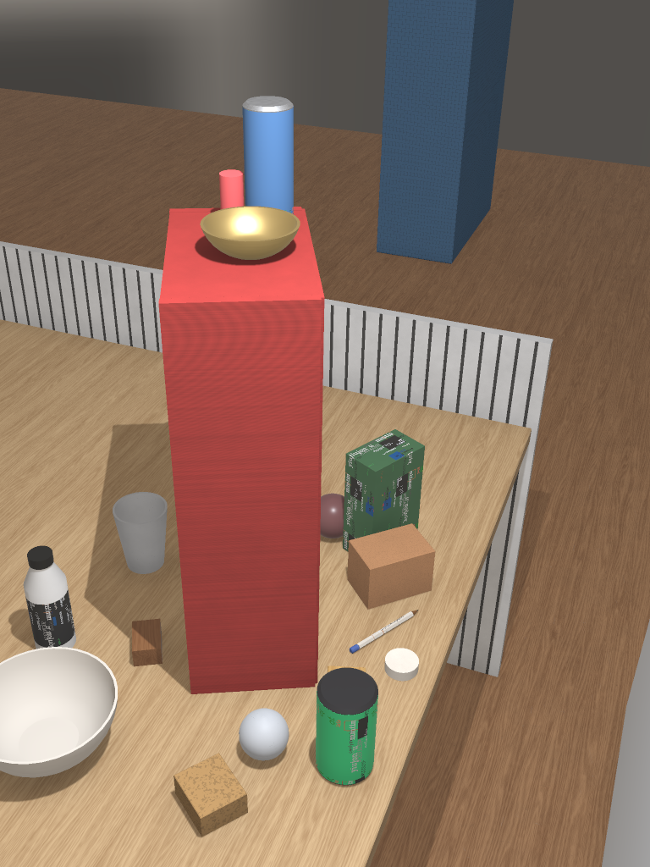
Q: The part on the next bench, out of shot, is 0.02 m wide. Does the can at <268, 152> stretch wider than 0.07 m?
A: Nope
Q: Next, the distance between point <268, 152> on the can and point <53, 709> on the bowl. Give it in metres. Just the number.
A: 0.69
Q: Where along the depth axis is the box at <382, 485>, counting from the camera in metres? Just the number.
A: 1.32
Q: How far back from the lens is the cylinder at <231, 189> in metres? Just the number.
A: 1.04
